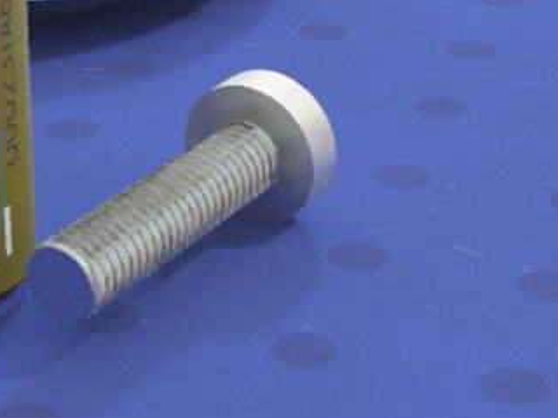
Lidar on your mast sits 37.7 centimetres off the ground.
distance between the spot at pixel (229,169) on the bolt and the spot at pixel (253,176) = 1 centimetre.
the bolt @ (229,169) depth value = 46.1 centimetres.
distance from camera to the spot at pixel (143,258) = 43.3 centimetres.
